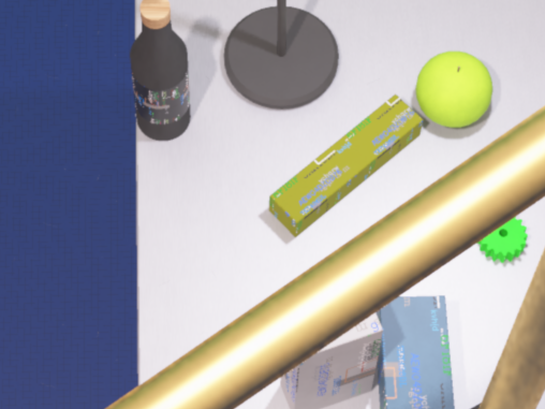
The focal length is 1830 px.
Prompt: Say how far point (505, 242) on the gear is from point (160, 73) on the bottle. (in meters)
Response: 0.406 m

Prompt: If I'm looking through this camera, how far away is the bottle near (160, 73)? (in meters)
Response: 1.873 m

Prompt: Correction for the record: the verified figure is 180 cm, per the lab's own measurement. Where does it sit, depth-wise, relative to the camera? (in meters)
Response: 1.8 m

